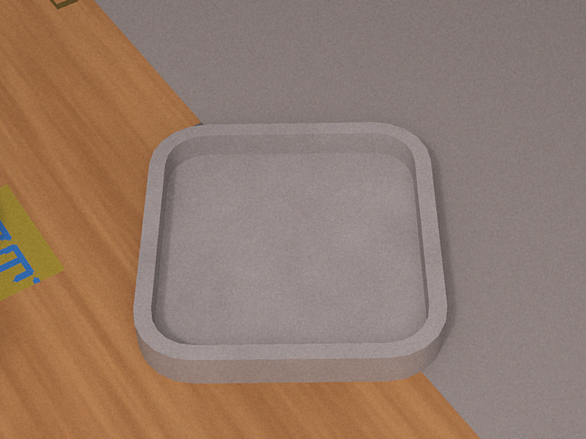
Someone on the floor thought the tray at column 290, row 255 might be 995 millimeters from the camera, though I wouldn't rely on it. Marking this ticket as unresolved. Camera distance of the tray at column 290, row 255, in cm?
38.3
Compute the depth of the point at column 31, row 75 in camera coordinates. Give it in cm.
44.9
